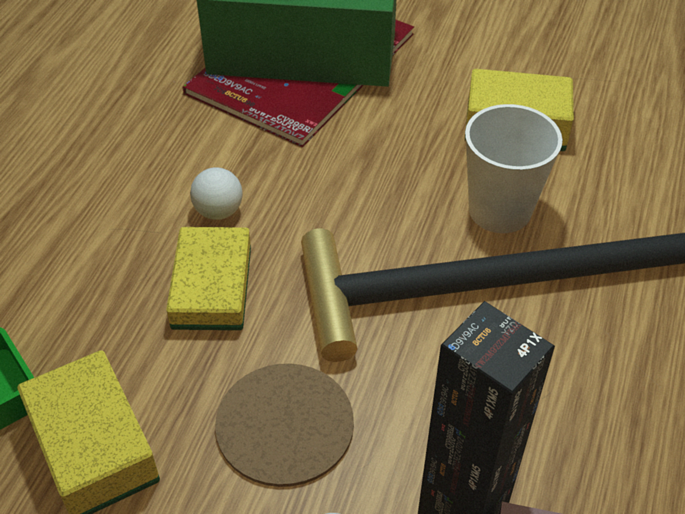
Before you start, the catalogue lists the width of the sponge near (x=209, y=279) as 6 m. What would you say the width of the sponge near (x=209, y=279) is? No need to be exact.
It looks closer to 6 cm, so I'd double-check that 6 m.
